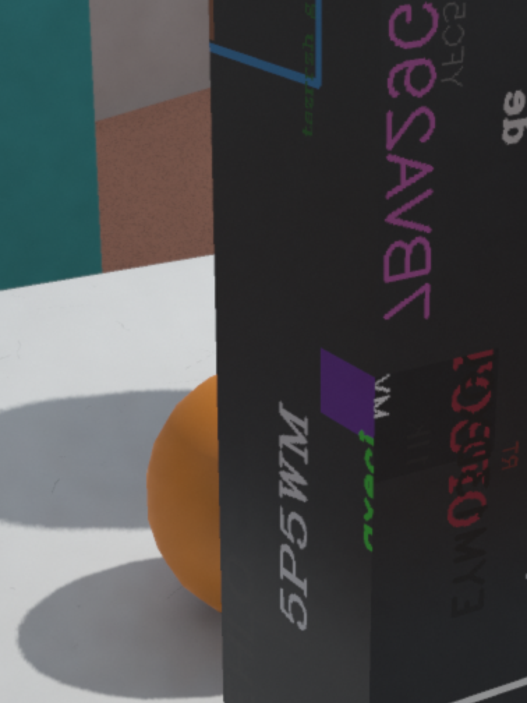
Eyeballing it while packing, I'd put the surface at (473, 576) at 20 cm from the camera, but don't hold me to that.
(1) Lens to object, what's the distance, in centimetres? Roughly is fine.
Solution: 32
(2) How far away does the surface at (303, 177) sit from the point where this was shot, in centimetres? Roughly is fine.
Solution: 30
